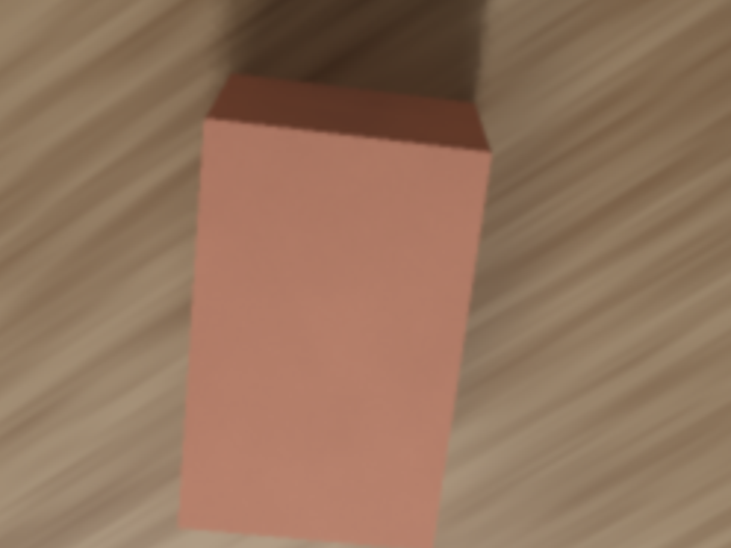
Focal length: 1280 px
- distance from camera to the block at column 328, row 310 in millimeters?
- roughly 237 mm
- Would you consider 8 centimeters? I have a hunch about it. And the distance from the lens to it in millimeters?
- roughly 237 mm
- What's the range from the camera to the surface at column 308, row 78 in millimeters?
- roughly 265 mm
